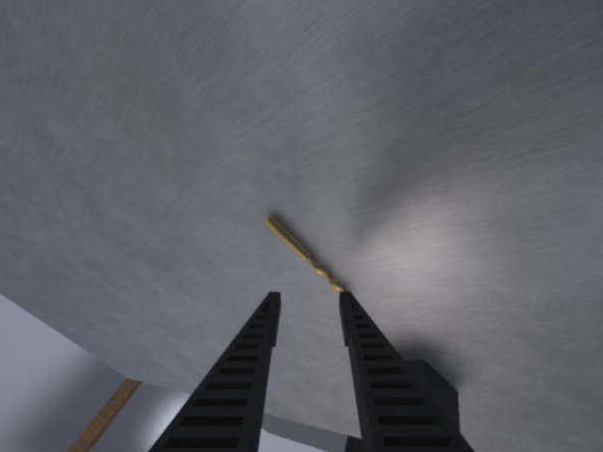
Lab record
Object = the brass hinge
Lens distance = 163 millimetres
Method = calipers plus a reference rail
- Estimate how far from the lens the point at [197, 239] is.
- 215 millimetres
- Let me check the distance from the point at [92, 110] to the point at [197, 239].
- 105 millimetres
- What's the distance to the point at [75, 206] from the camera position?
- 257 millimetres
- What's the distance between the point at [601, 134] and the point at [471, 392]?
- 208 millimetres
